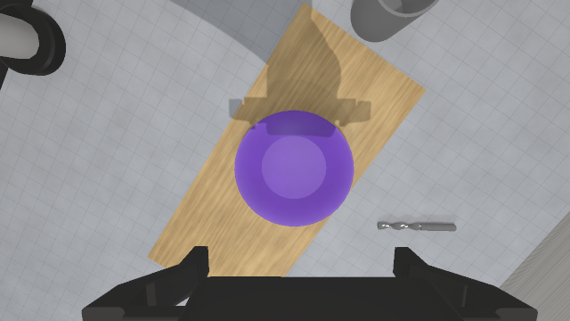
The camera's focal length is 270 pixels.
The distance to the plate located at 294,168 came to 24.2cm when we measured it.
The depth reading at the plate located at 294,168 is 24.2cm.
